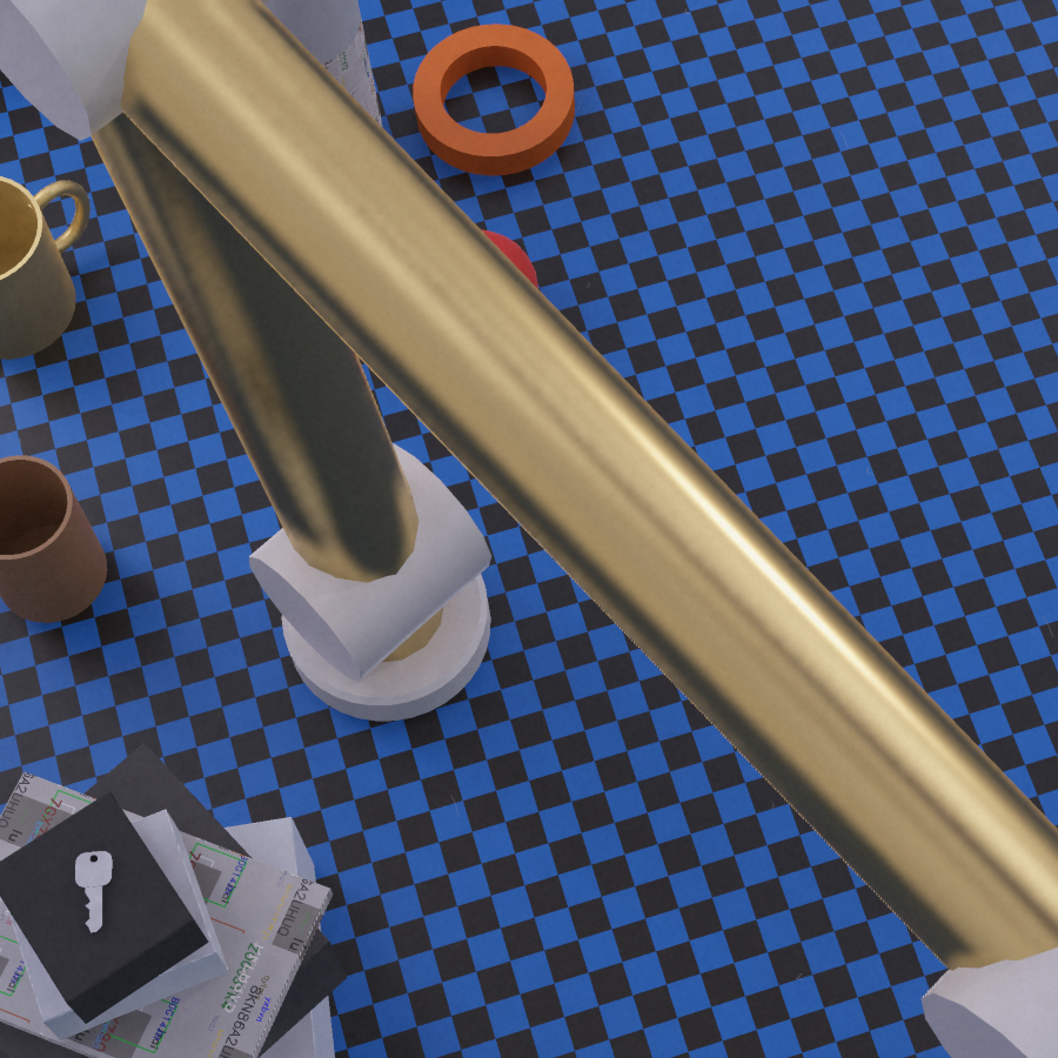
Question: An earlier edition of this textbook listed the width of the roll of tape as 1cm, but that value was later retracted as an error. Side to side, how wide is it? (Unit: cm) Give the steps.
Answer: Depth ≈ 169.4 cm
Edges: (414, 105), (574, 94)
Span in the image = √((574 - 414)² + (105 - 94)²) = 160 px
Focal length ≈ 2380 px
Real span = depth · span in the image / focal length = 169.4 · 160 / 2380 = 11.4 cm
